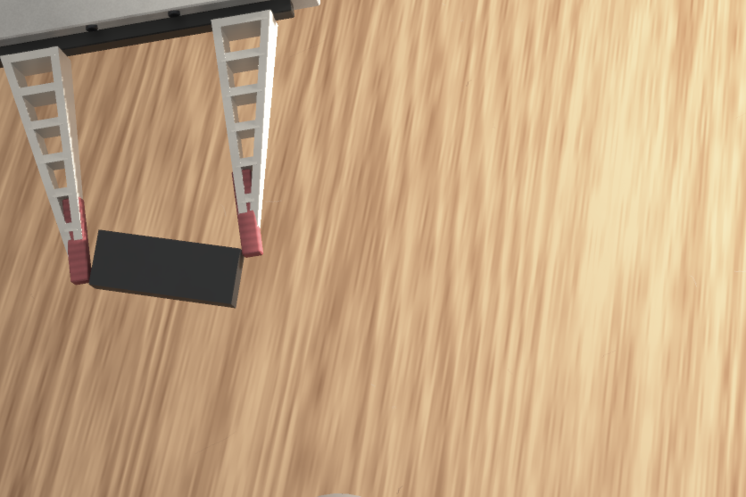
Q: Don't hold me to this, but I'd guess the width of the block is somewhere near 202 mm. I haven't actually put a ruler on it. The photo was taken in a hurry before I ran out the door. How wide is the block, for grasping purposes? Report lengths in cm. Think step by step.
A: Depth ≈ 74.3 cm
Opposite edges: (162, 297), (170, 239)
Apparent span = √((170 − 162)² + (297 − 239)²) = 59 px
Focal length ≈ 1900 px
Real span = depth × apparent span / focal length = 74.3 × 59 / 1900 = 2.3 cm
